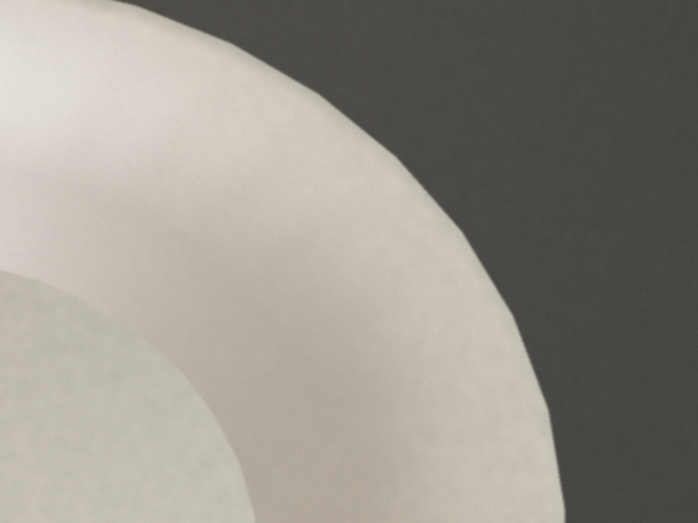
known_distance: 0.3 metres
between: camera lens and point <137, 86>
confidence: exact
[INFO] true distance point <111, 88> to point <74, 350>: 0.03 metres
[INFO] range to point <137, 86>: 0.3 metres
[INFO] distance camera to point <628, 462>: 0.29 metres
